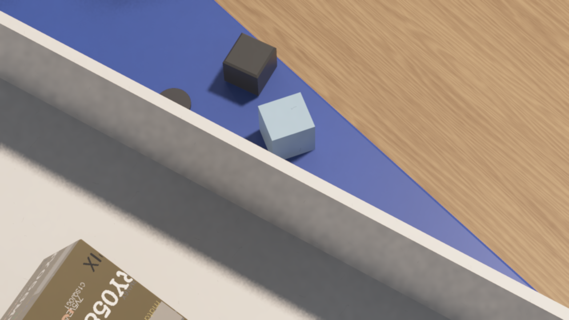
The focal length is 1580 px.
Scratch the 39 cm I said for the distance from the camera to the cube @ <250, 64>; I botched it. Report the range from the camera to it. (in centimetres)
About 89.8 cm.
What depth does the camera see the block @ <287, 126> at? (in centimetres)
Depth: 87.4 cm.
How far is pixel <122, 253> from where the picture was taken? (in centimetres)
Depth: 86.5 cm.
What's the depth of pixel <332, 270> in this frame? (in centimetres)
Roughly 85.8 cm.
